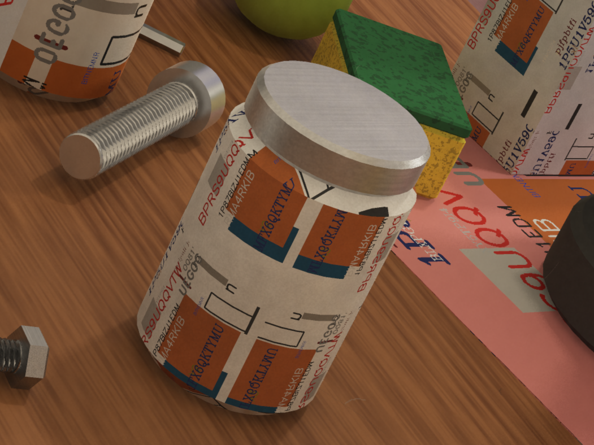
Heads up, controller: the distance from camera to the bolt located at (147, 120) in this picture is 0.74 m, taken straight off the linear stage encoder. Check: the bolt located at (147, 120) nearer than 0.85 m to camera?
Yes.
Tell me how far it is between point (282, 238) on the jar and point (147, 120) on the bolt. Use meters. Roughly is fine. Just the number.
0.14
